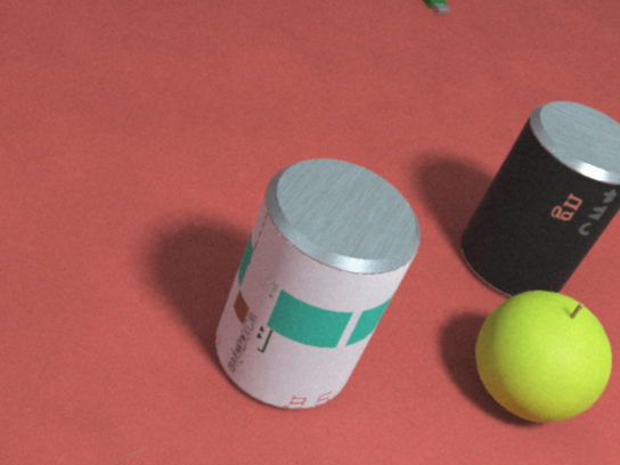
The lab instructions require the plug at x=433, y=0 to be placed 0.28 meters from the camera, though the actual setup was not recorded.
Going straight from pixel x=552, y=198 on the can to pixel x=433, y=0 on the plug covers 0.38 meters.
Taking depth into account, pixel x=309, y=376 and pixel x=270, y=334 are 0.03 meters apart.
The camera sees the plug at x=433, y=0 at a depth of 0.81 meters.
